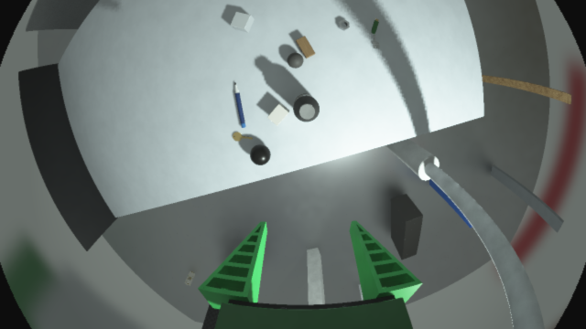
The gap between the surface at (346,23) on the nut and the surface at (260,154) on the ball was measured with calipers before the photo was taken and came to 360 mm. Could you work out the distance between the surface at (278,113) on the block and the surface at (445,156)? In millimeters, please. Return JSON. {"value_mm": 1650}
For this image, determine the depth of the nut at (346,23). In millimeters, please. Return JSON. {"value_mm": 332}
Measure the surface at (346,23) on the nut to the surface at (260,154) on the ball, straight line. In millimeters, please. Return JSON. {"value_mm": 360}
